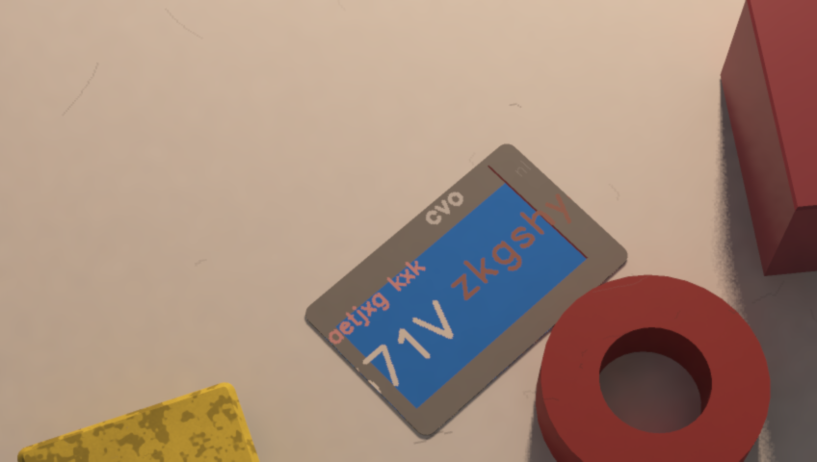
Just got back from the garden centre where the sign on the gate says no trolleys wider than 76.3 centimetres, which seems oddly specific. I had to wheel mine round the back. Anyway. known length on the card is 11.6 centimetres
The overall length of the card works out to 11.6 centimetres.
